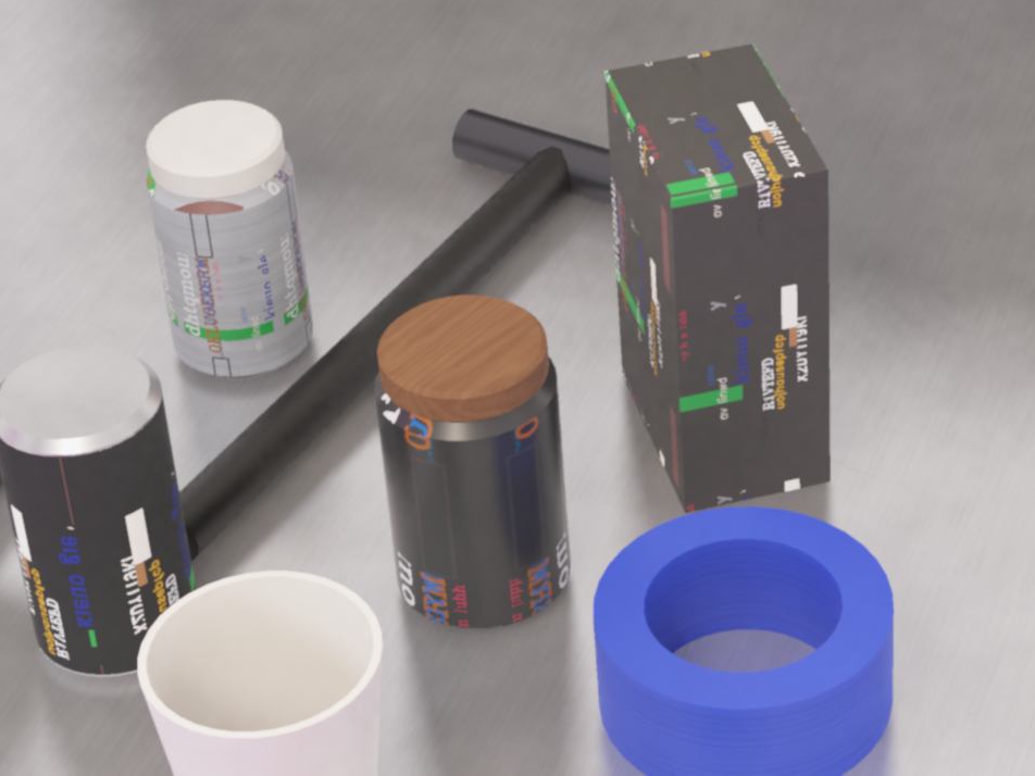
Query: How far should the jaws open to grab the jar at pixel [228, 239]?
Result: approximately 0.06 meters
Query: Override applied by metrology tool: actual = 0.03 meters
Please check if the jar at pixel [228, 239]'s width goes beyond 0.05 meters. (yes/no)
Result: no
